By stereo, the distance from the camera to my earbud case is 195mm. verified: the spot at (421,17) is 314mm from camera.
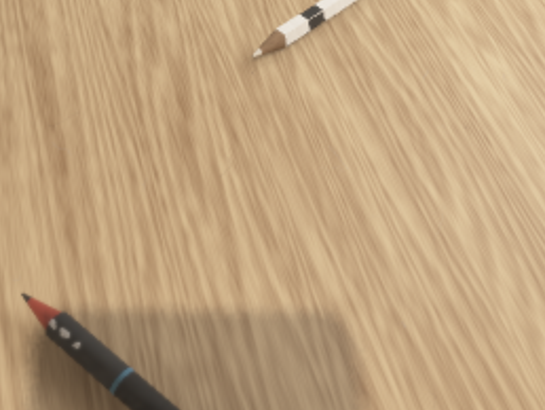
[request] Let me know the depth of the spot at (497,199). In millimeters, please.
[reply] approximately 256 mm
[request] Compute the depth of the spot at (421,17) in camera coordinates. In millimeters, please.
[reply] 314 mm
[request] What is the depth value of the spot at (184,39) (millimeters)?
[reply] approximately 279 mm
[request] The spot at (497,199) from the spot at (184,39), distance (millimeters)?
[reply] approximately 127 mm
